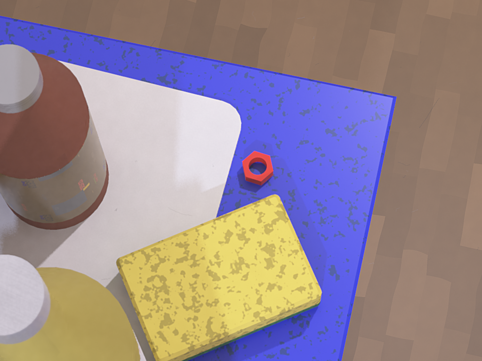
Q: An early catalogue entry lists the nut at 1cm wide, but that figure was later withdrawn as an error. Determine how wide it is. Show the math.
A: Depth: about 89.0 cm
Opposite edges: (244, 171), (271, 164)
Size in the image = sqrt((271 - 244)^2 + (171 - 164)^2) = 28 px
Focal length: about 1570 px
Actual size = depth * size in the image / focal length = 89.0 * 28 / 1570 = 1.6 cm
